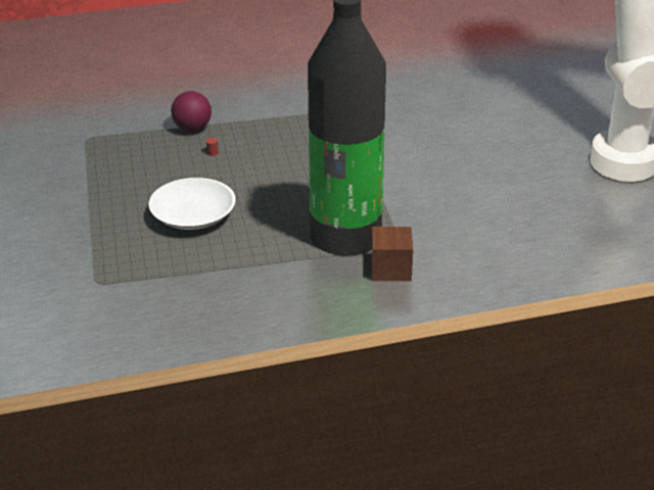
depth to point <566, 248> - 4.6 feet.
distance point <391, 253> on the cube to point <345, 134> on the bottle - 0.5 feet.
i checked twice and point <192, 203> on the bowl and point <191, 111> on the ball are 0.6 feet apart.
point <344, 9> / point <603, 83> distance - 2.2 feet.
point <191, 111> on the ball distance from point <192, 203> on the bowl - 0.6 feet.
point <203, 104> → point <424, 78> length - 1.2 feet.
